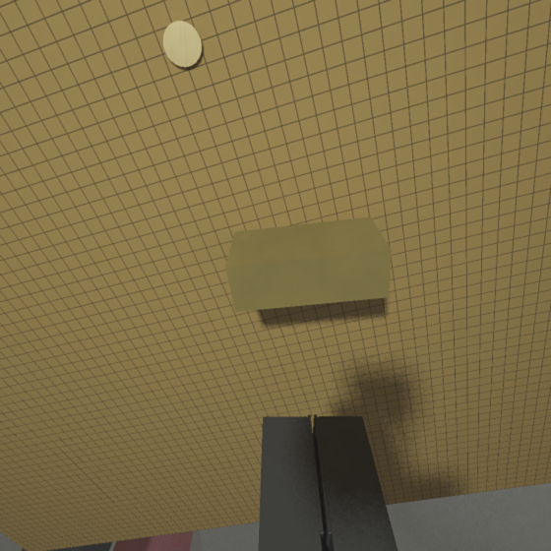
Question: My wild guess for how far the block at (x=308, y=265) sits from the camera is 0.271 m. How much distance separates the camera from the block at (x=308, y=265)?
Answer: 0.189 m

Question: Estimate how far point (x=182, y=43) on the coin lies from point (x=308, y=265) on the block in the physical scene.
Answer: 0.13 m

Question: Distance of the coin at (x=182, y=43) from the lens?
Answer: 0.176 m

